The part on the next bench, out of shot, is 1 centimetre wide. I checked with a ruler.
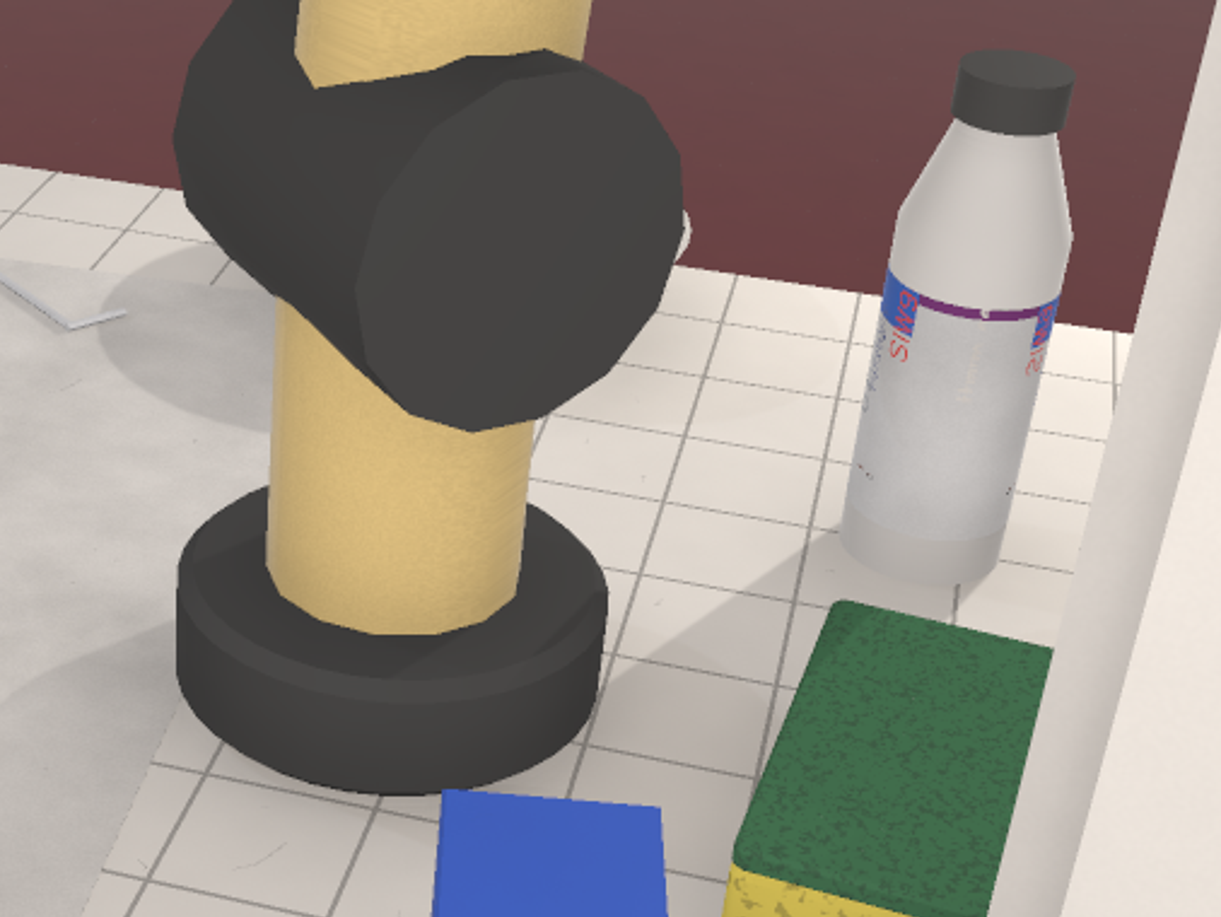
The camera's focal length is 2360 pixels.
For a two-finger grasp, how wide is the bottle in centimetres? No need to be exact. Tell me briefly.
Around 5 centimetres, I'd say.
